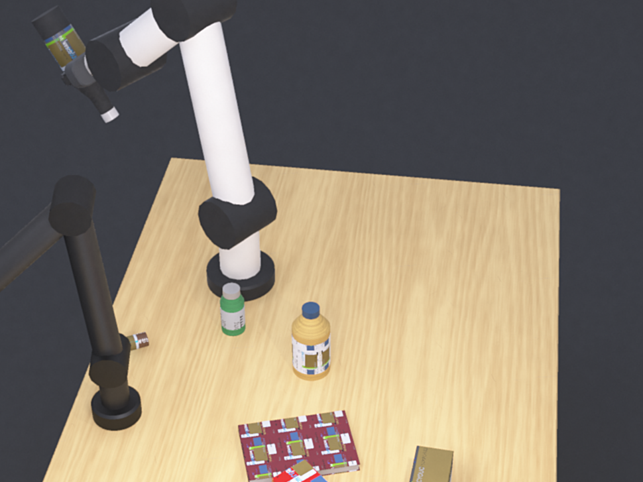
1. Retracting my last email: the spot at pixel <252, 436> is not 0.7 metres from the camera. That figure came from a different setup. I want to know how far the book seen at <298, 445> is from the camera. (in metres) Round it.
2.2 metres, roughly.
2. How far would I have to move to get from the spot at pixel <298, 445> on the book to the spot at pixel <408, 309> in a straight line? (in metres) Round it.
Somewhere around 0.4 metres.
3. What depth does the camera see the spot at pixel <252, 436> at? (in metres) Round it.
Depth: 2.2 metres.
